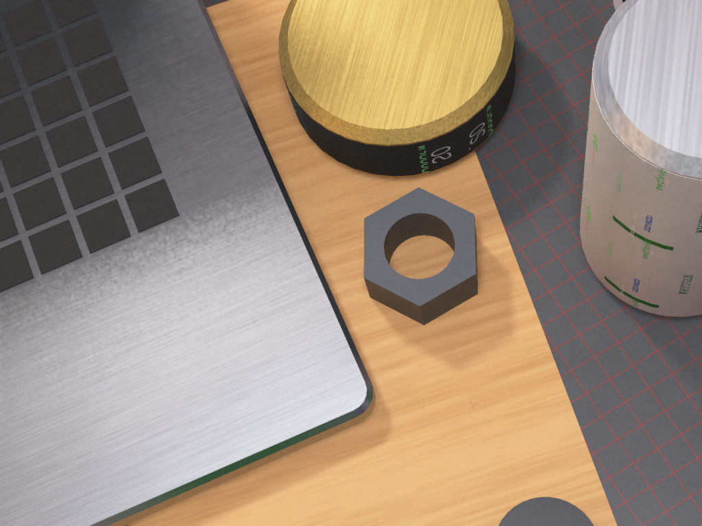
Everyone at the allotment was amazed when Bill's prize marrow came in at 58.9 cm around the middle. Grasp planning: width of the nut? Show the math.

Distance from the camera ≈ 48.6 cm
Endpoints: (364, 256), (476, 256)
Span in the image = 476 − 364 = 112 px
Focal length ≈ 1410 px
Real span = distance from the camera × span in the image / focal length = 48.6 × 112 / 1410 = 3.9 cm
